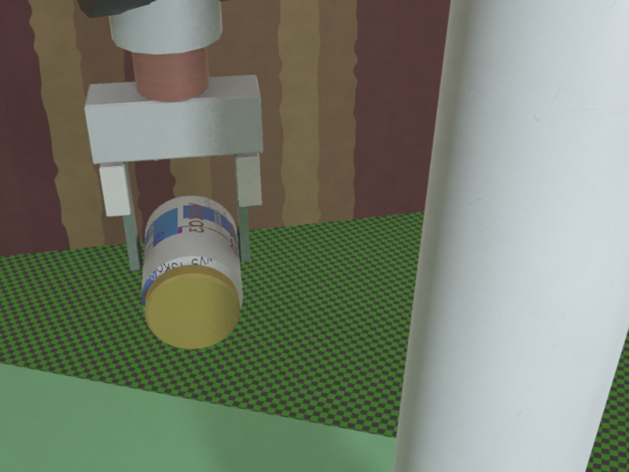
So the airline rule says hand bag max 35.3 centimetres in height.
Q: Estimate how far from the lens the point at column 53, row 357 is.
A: 222.2 centimetres
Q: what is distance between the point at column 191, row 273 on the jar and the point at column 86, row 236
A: 211.5 centimetres
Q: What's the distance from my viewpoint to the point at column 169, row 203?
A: 73.9 centimetres
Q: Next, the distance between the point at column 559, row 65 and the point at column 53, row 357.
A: 214.5 centimetres
